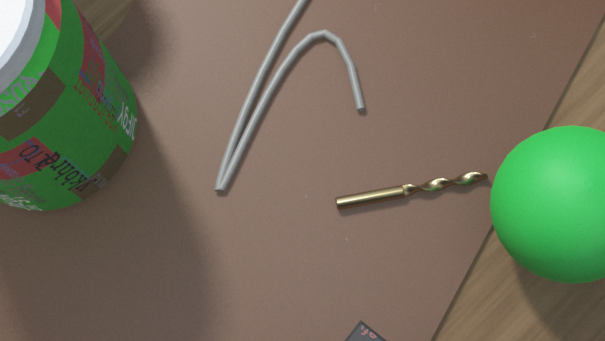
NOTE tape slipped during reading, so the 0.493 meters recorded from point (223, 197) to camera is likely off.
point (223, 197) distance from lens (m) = 0.421
